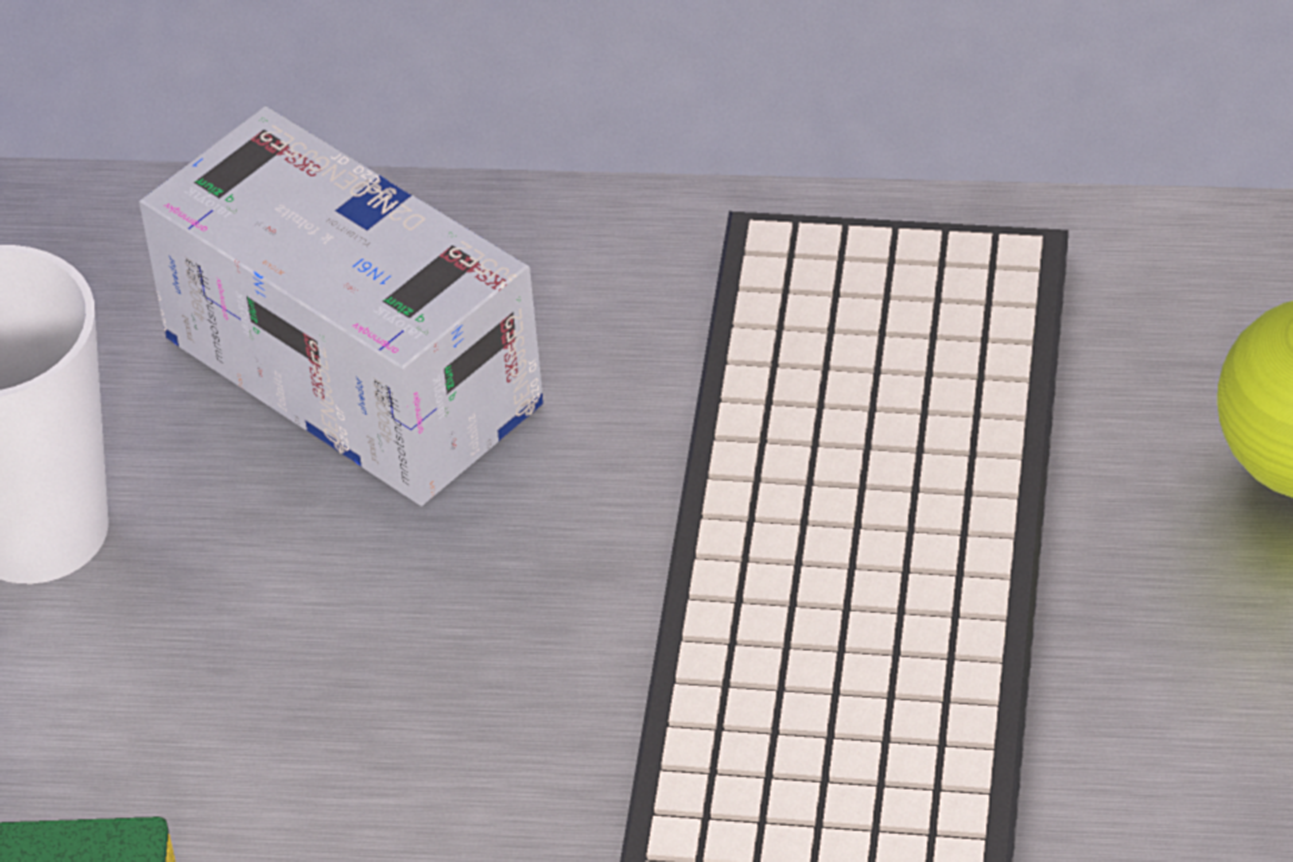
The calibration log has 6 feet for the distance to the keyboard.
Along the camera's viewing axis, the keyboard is 6 feet out.
